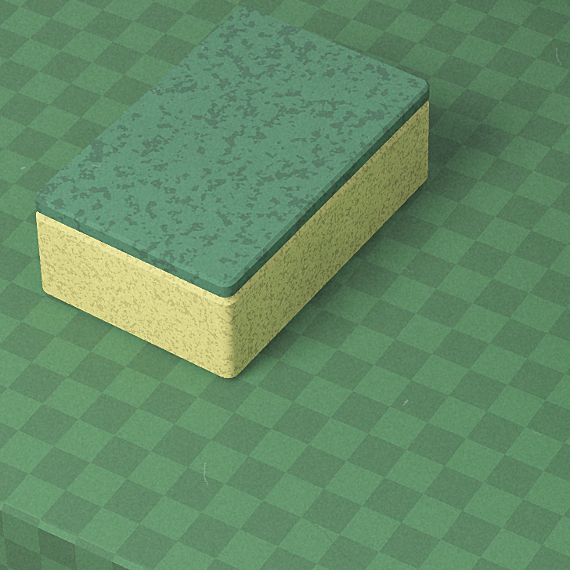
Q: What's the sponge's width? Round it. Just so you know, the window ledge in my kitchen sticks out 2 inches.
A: 3 inches
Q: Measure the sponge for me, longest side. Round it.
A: 4 inches
